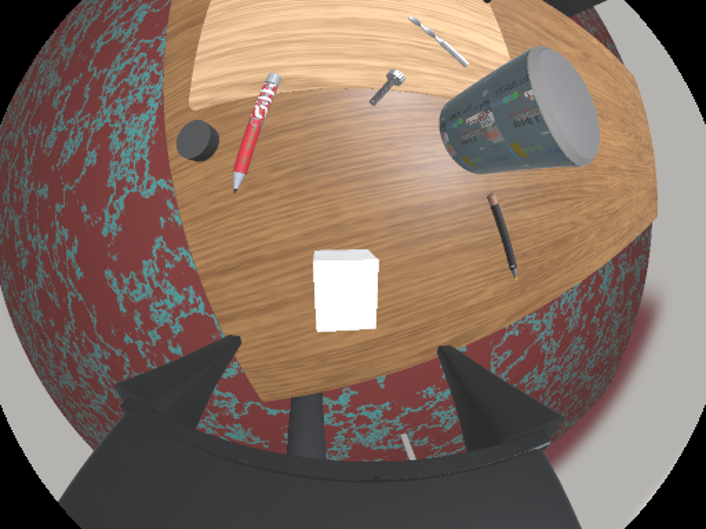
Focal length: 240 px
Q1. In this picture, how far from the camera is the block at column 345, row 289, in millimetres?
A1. 150

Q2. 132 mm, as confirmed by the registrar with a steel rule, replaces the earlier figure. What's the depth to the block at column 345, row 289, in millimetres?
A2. 132

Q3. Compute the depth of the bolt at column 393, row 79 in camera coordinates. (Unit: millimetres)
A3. 125

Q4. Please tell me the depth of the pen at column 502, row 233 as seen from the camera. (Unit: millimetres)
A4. 167

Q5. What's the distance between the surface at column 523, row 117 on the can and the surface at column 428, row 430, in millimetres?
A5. 1509

